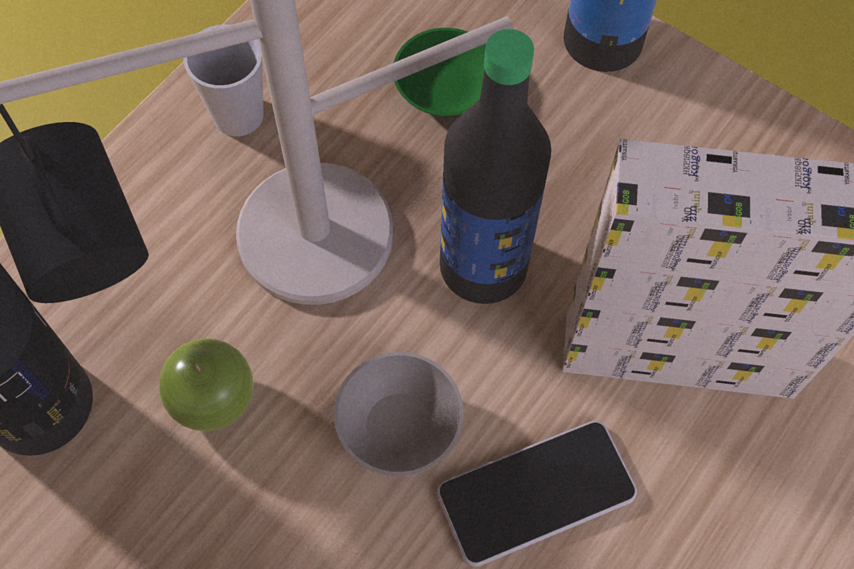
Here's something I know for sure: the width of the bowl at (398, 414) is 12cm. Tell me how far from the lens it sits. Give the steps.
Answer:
Physical span ≈ 12.0 cm (as stated)
Edge pixels: (353, 458), (443, 369)
Span in pixels = √((443 − 353)² + (458 − 369)²) = 127 px
Focal length ≈ 1110 px
Depth = focal length × physical span / span in pixels = 1110 × 12.0 / 127 = 104.9 cm
